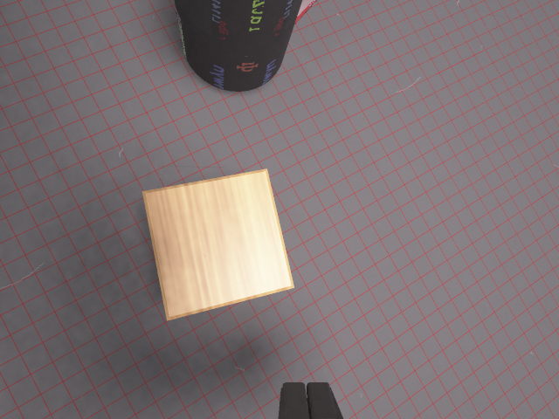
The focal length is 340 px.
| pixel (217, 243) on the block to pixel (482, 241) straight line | 191 mm. |
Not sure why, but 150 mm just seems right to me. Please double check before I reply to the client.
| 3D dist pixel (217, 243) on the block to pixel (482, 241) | 191 mm. |
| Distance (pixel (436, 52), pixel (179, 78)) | 186 mm. |
